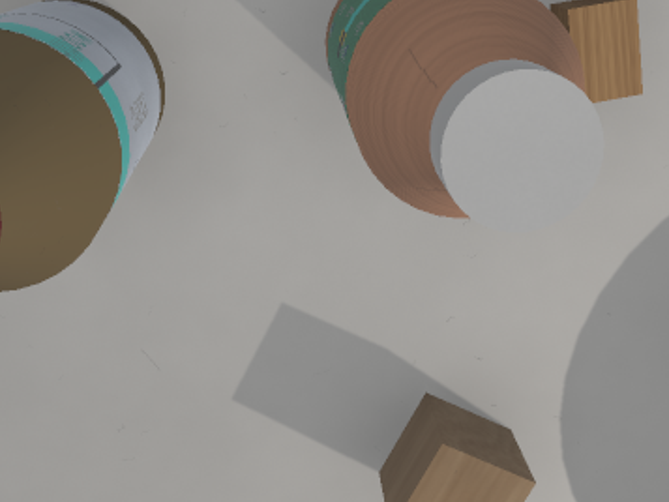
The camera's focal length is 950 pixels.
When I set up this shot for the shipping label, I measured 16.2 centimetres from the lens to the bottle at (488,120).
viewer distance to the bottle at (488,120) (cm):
16.2
